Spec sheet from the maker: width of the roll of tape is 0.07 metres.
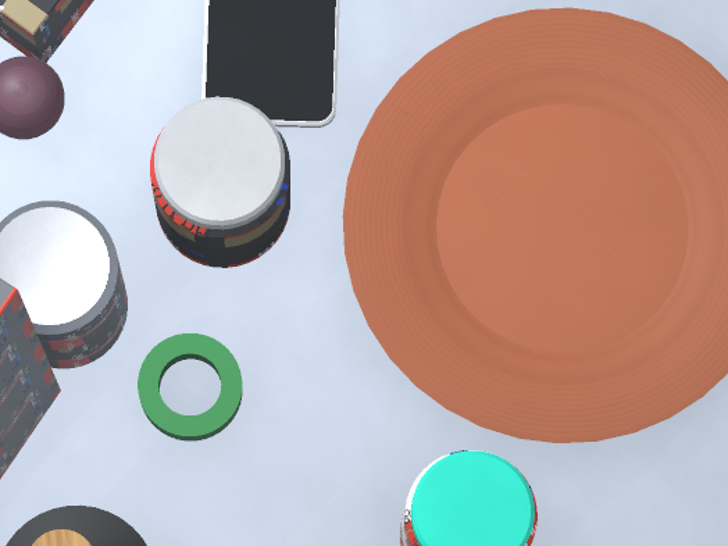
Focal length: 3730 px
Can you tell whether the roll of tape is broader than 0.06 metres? Yes.
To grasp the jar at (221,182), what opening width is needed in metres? 0.09 metres.
